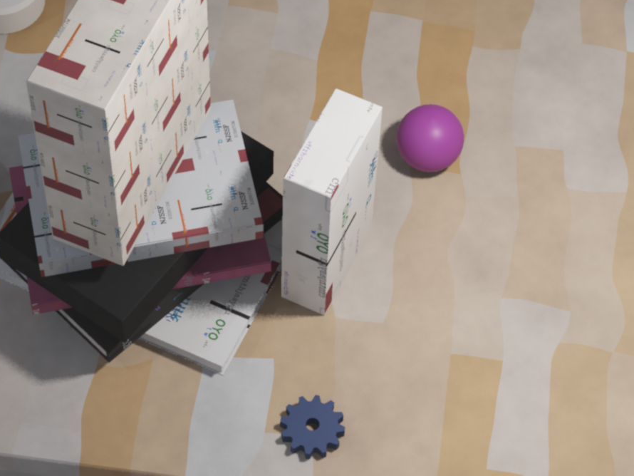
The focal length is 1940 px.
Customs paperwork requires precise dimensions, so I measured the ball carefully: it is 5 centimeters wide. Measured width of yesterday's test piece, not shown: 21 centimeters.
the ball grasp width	5 centimeters.
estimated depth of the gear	134 centimeters.
